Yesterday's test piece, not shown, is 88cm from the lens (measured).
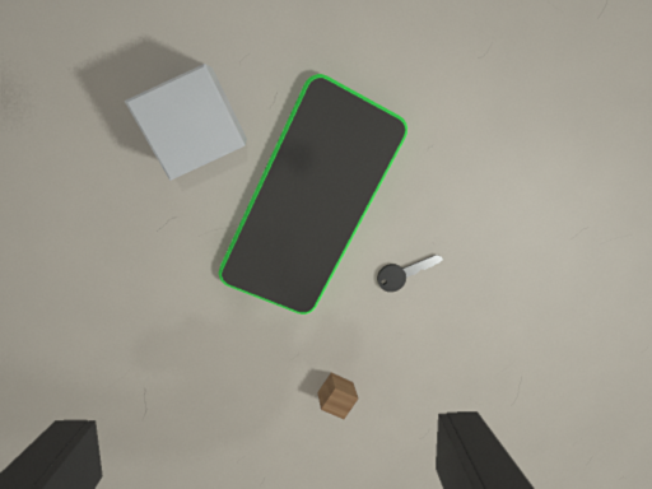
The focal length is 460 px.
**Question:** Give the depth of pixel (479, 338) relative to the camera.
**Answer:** Approximately 33.8cm.

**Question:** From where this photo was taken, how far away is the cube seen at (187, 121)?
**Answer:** Approximately 22.3cm.

